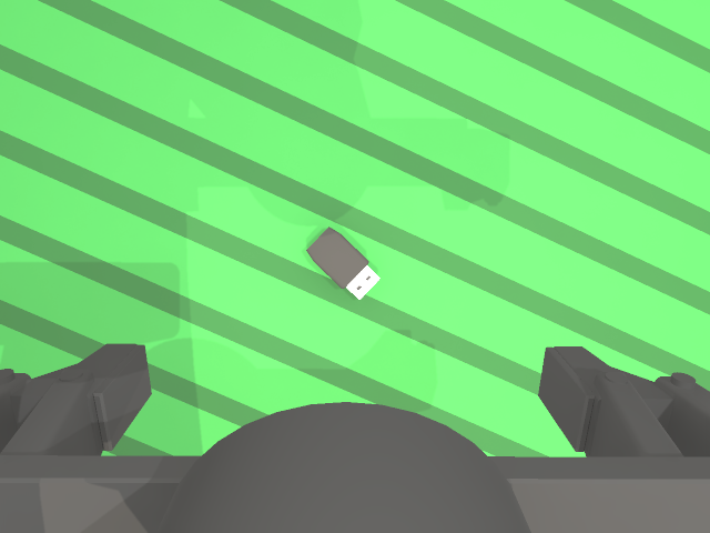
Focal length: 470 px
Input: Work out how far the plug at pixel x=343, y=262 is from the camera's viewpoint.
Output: ~21.2cm
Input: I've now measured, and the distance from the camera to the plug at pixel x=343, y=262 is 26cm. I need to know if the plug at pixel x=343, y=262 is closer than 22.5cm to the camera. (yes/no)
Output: No
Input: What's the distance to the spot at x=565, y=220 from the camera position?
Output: ~27.8cm
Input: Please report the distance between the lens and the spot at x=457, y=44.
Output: ~27.2cm
